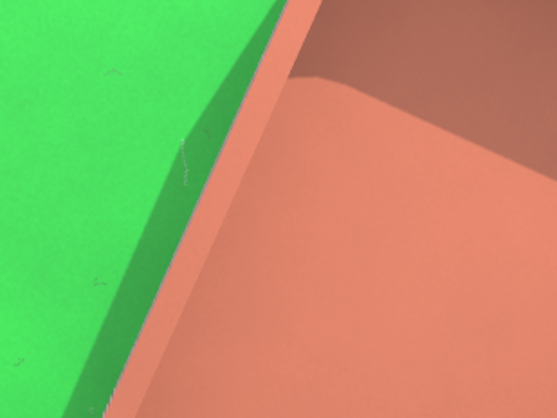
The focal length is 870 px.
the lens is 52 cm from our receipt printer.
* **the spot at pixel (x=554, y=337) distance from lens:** 15.5 cm
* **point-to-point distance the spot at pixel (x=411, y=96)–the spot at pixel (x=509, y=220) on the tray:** 2.8 cm
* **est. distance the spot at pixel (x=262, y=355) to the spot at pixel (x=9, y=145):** 5.6 cm
